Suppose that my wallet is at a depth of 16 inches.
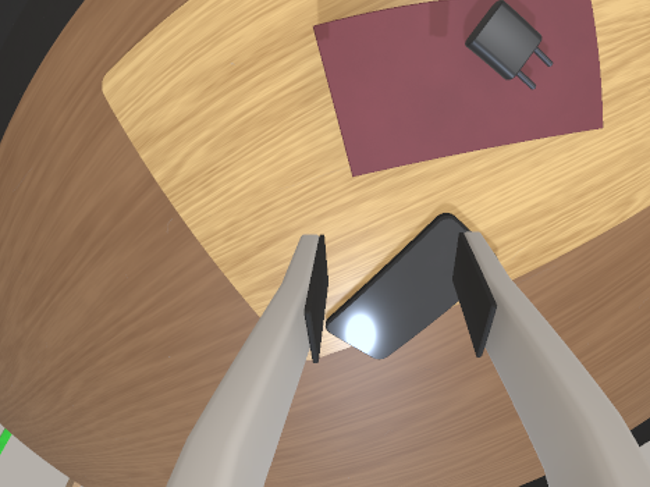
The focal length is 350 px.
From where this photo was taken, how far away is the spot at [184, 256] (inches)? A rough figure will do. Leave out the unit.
12
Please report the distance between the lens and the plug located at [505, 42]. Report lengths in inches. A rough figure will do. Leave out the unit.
6
